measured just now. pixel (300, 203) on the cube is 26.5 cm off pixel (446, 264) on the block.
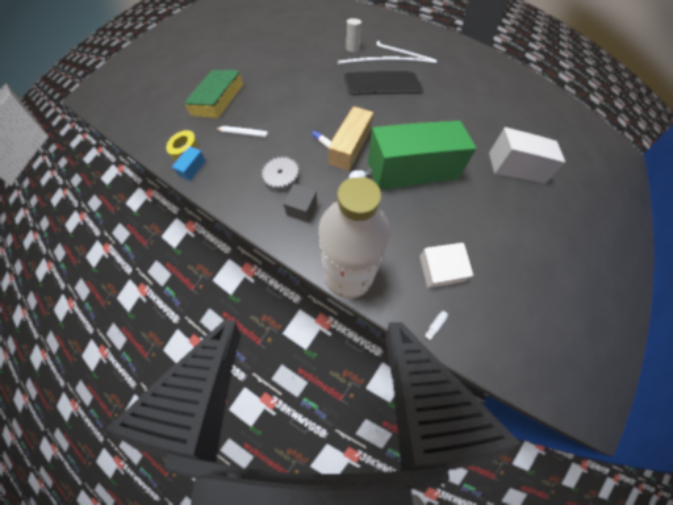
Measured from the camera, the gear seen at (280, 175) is 54.4 cm away.
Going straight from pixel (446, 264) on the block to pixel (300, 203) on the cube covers 26.5 cm.
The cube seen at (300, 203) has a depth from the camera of 49.7 cm.
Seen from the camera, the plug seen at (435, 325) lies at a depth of 44.8 cm.
